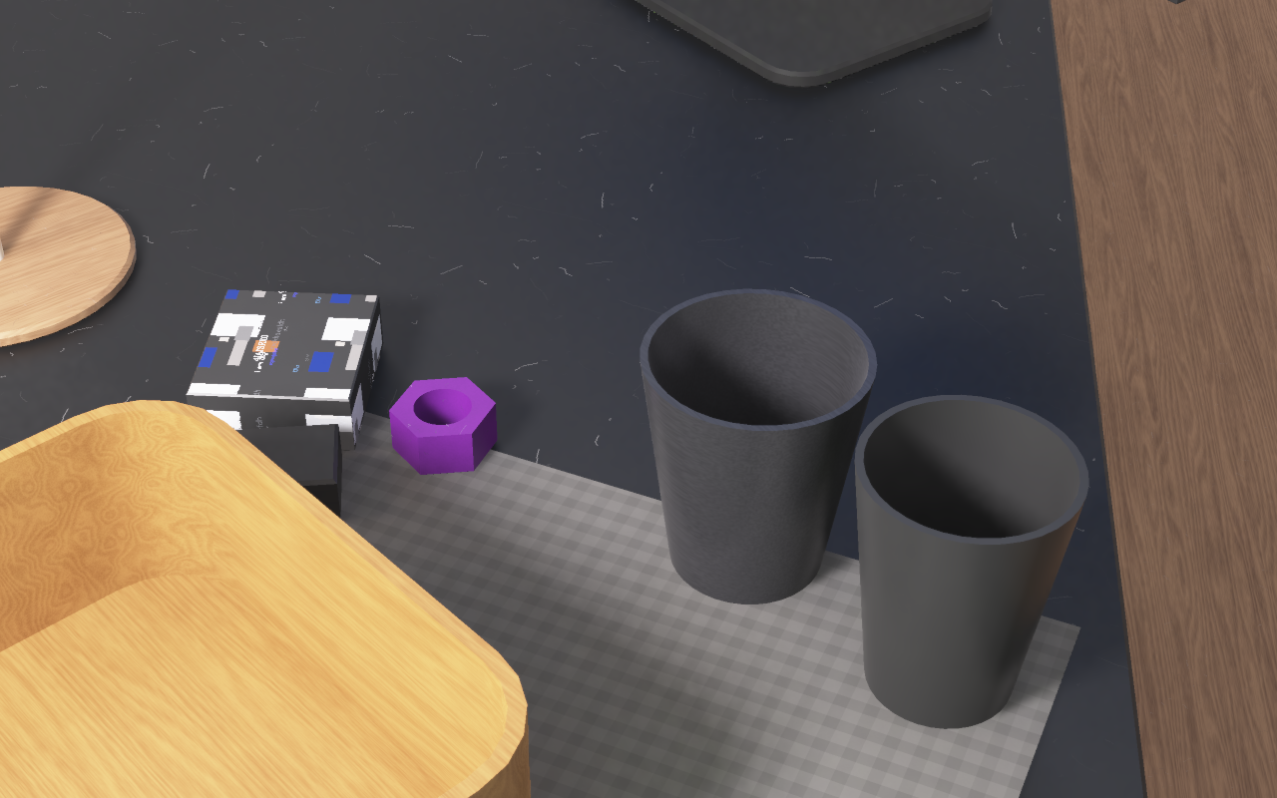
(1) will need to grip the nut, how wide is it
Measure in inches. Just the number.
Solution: 1.7
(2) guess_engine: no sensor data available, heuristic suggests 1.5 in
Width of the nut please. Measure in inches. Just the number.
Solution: 1.7
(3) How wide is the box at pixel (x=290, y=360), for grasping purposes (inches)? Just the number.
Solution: 2.8
